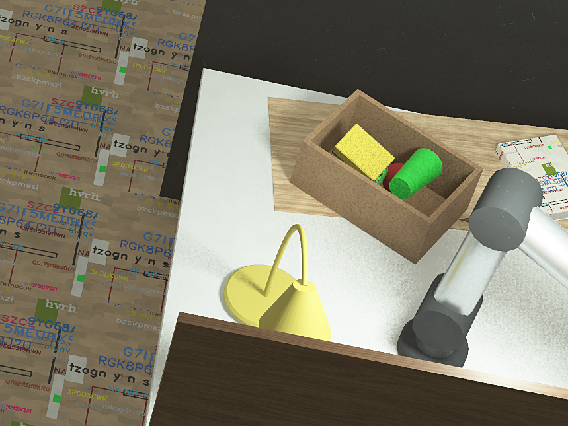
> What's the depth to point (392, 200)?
Approx. 13.2 ft
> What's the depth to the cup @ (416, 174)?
Approx. 13.4 ft
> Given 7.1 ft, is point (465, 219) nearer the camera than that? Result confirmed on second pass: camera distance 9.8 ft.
No
